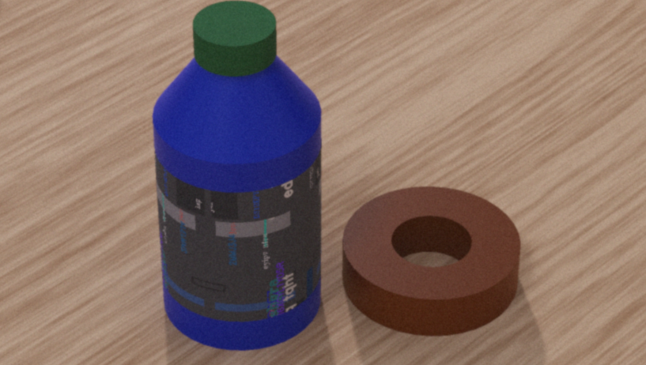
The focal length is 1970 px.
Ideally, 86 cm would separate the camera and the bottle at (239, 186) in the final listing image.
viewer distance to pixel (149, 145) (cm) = 86
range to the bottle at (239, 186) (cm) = 71
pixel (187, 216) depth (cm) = 72
